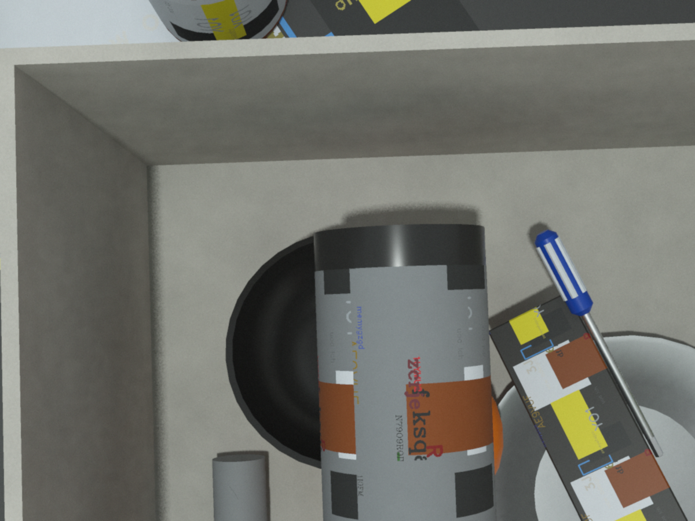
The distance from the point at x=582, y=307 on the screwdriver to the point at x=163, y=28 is 27.1 centimeters.
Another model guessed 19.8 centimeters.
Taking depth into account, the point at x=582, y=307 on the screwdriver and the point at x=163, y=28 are 27.1 centimeters apart.
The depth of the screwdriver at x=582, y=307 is 46.8 centimeters.
